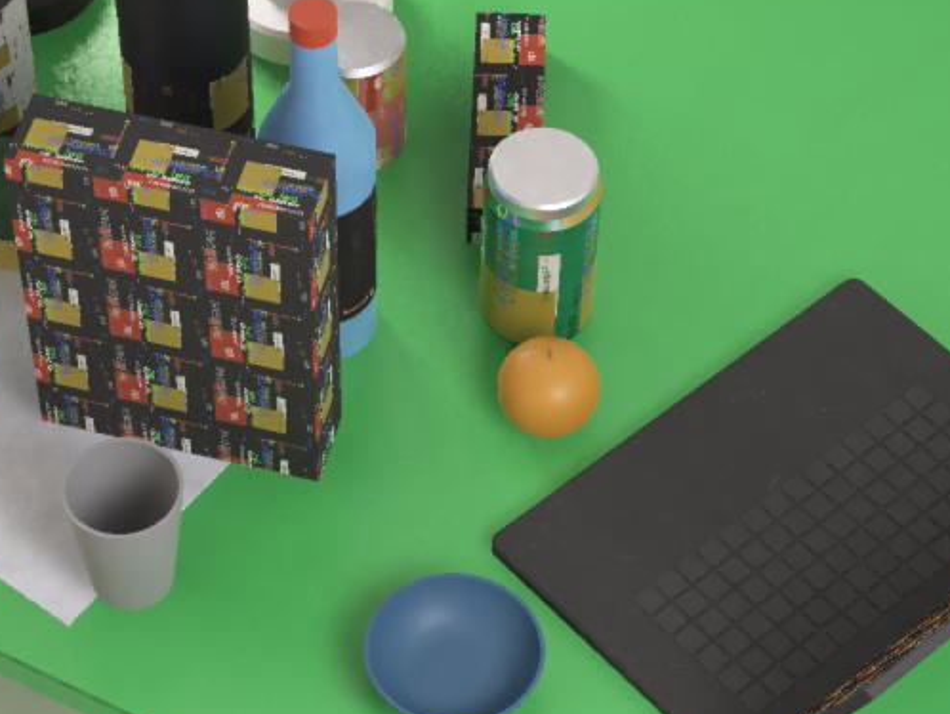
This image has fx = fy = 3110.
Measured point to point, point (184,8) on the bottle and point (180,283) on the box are 0.2 m apart.
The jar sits 2 m from the camera.
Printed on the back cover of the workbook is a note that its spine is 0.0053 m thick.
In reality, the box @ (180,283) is 0.2 m wide.
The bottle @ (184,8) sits 2 m from the camera.
